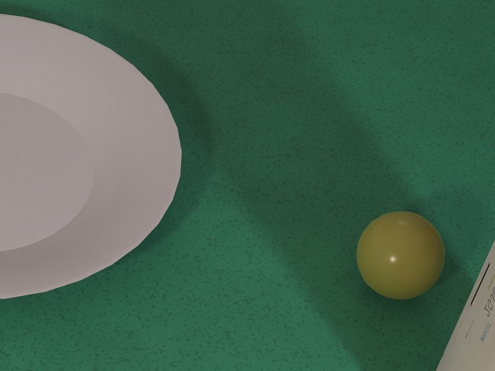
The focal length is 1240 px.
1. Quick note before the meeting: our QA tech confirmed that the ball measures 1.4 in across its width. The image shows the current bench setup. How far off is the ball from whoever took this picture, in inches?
19.3 in.
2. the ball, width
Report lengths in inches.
1.4 in.
